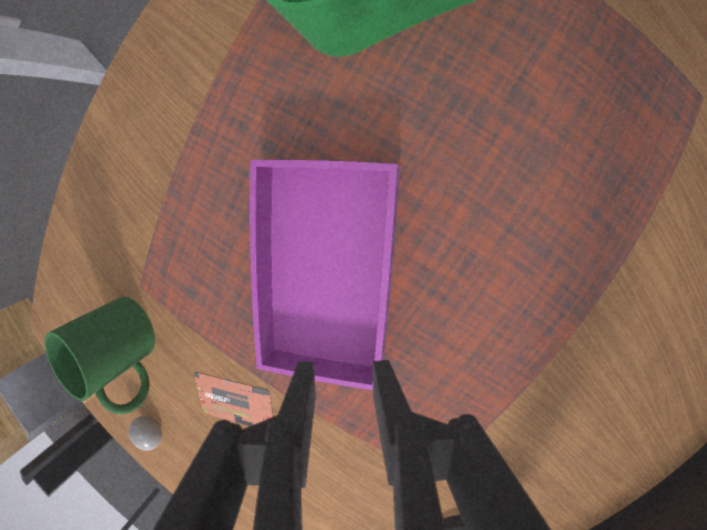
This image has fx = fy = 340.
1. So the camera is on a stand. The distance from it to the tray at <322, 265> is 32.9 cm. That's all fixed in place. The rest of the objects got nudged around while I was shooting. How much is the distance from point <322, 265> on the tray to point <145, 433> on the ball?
Around 40.2 cm.
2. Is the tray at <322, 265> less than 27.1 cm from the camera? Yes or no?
No.
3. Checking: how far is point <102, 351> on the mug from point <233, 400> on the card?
Around 18 cm.
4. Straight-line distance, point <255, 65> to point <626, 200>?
Around 38.8 cm.
